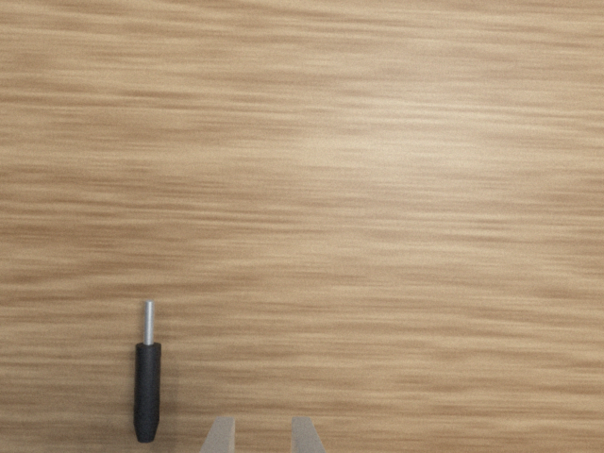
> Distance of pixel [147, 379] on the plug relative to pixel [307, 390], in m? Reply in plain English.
Straight line: 0.064 meters.
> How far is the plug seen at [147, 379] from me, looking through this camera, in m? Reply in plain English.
It's 0.217 meters away.
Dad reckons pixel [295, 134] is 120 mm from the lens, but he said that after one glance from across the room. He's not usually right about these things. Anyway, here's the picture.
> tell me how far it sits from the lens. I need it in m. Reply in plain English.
I'd estimate 0.227 meters.
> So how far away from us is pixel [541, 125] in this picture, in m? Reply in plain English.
0.234 meters, roughly.
